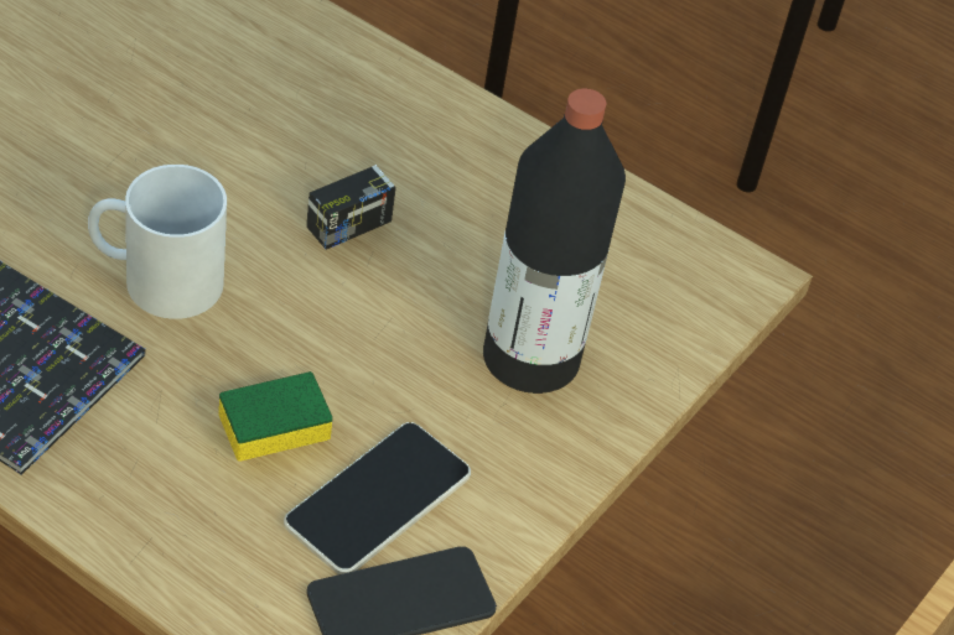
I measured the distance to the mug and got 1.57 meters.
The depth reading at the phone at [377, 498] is 1.51 meters.
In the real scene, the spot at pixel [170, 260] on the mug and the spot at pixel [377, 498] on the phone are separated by 0.24 meters, point to point.
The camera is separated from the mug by 1.57 meters.
